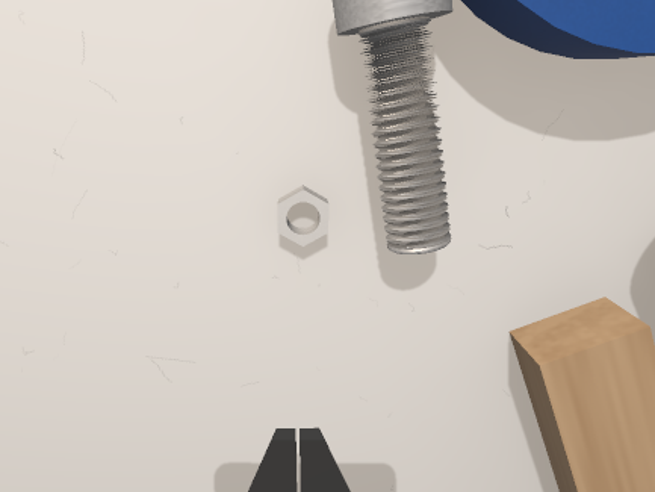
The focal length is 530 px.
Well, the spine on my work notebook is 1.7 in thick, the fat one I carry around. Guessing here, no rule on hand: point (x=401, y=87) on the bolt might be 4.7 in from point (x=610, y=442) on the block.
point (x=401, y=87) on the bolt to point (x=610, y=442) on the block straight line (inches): 4.2
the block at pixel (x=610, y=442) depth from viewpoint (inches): 5.6
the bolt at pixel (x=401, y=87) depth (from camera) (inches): 4.5
